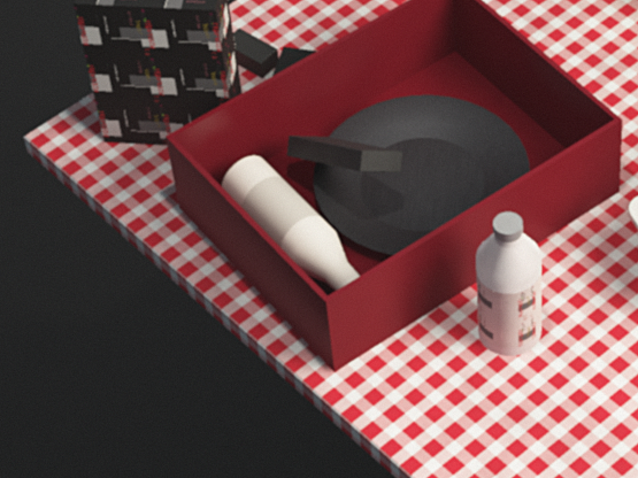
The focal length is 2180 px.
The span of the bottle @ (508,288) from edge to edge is 0.07 m.
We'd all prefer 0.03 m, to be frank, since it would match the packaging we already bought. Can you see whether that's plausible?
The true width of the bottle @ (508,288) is 0.07 m.
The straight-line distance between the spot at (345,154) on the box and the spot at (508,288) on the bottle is 0.26 m.
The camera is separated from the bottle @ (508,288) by 2.24 m.
